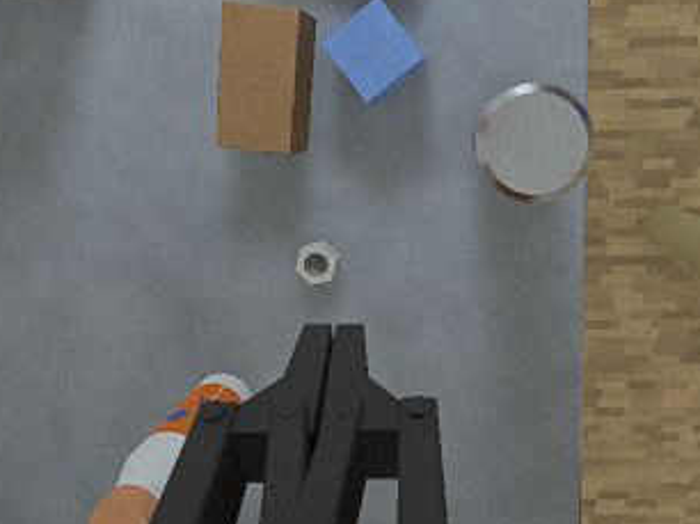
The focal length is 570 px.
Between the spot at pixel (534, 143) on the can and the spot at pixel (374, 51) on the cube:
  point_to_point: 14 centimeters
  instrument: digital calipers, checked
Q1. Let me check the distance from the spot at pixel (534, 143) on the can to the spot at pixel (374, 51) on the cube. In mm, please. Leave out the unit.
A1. 140

